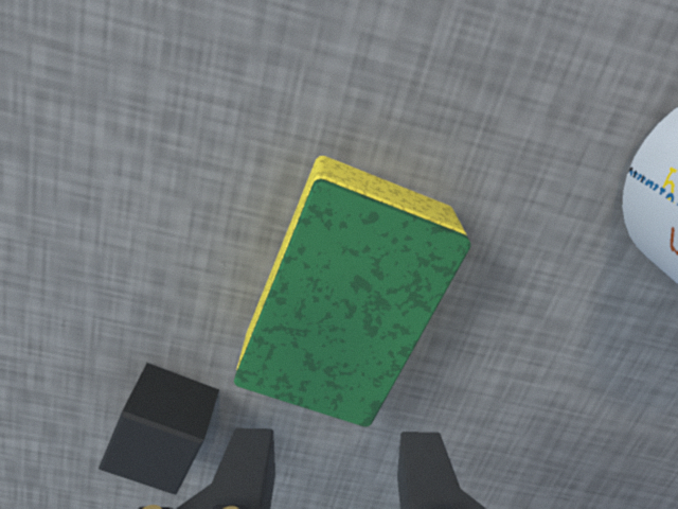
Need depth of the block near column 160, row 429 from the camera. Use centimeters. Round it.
About 22 centimetres
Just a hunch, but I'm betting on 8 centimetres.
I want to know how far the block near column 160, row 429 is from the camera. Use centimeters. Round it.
About 22 centimetres
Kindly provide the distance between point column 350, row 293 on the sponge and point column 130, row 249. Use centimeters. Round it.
About 9 centimetres
